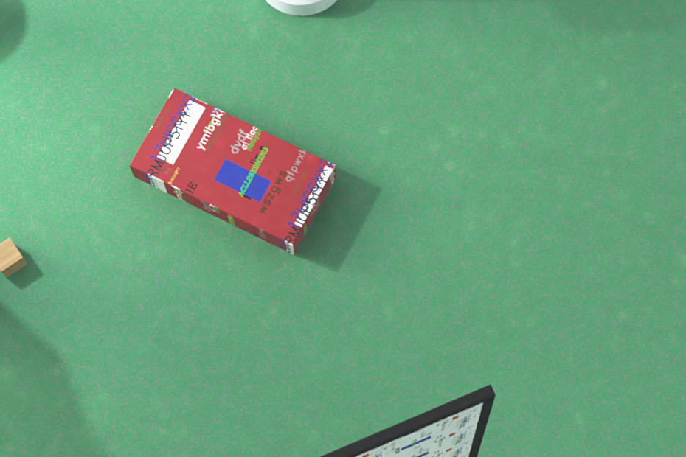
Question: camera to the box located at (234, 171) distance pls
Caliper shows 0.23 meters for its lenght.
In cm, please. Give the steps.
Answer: Physical size = 23.0 cm (given)
Edge pixels: (150, 129), (317, 211)
Size in pixels = √((317 - 150)² + (211 - 129)²) = 186 px
Focal length ≈ 1910 px
Distance = focal length × physical size / size in pixels = 1910 × 23.0 / 186 = 236.2 cm
